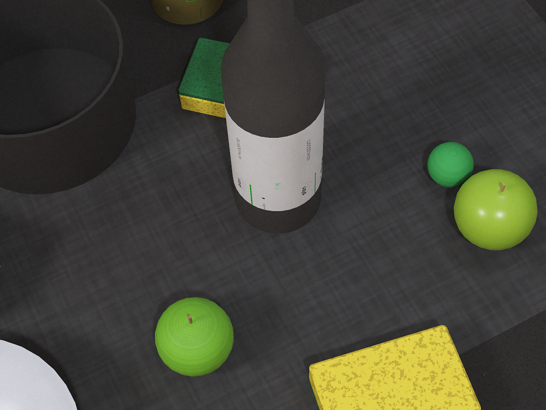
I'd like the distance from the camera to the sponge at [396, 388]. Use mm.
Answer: Maybe 753 mm.
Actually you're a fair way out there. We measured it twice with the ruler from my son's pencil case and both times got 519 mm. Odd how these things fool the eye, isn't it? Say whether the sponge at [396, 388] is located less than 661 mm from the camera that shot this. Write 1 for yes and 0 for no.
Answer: 1
